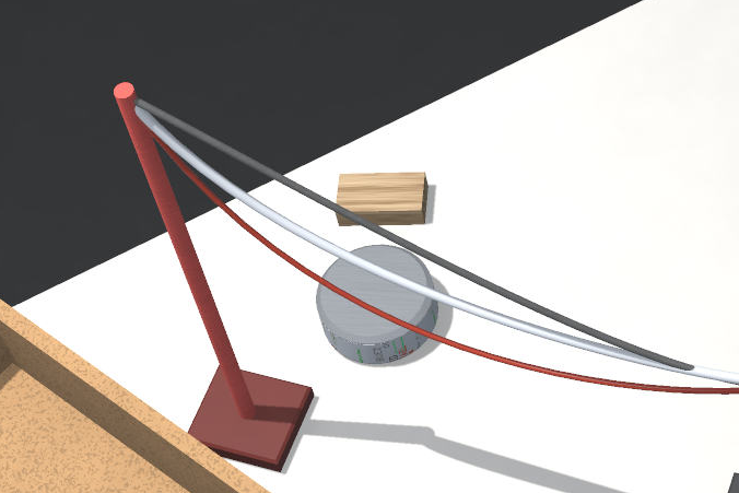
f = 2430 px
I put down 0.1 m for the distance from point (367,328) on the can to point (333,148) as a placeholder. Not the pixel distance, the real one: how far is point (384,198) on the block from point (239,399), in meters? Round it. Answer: Around 0.2 m, point to point.
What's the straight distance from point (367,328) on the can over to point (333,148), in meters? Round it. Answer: Somewhere around 1.3 m.
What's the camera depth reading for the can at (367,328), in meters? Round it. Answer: Close to 1.7 m.
